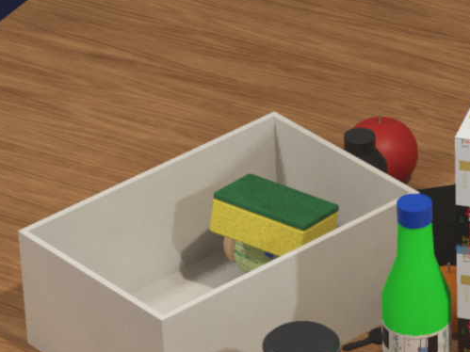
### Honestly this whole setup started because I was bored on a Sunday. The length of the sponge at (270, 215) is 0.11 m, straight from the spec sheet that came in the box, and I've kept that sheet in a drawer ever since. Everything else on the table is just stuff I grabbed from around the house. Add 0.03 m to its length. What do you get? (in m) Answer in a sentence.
That would be 0.14 m.

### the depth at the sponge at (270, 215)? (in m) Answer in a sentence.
The camera is 3.68 m from the sponge at (270, 215).

